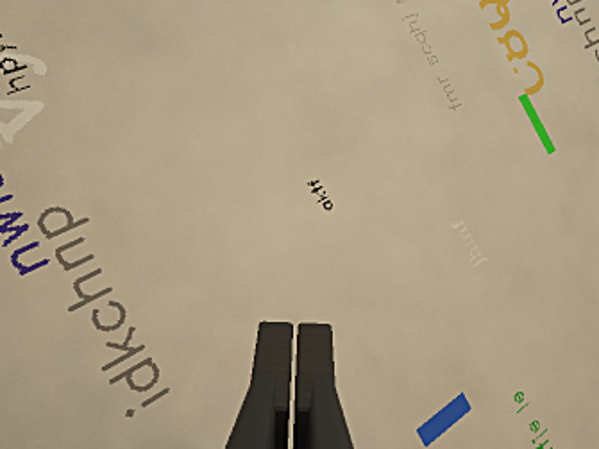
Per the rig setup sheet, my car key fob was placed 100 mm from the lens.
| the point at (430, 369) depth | 233 mm |
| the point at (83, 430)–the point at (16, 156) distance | 104 mm |
